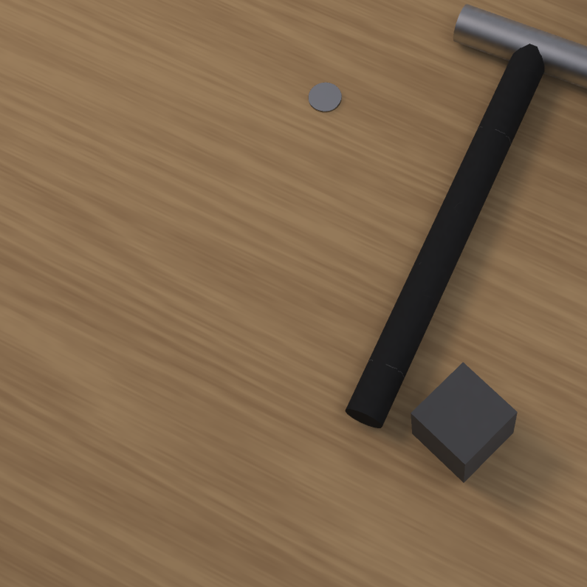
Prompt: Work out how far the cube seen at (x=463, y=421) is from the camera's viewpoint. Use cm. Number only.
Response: 74.8

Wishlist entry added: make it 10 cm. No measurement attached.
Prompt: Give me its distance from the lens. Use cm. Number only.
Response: 74.8

